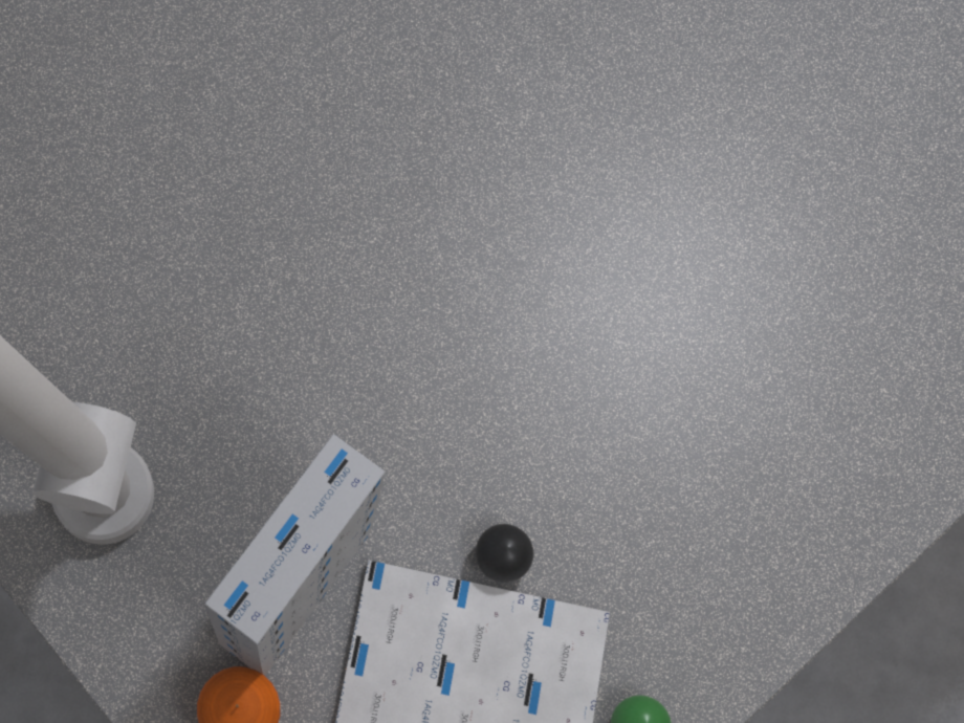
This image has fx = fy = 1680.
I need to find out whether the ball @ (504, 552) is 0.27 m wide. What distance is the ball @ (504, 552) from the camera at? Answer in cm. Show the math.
Real span ≈ 5.5 cm
Opposite edges: (483, 532), (525, 574)
Apparent span = √((525 - 483)² + (574 - 532)²) = 59 px
Depth = focal length · real span / apparent span = 1680 · 5.5 / 59 = 156.6 cm
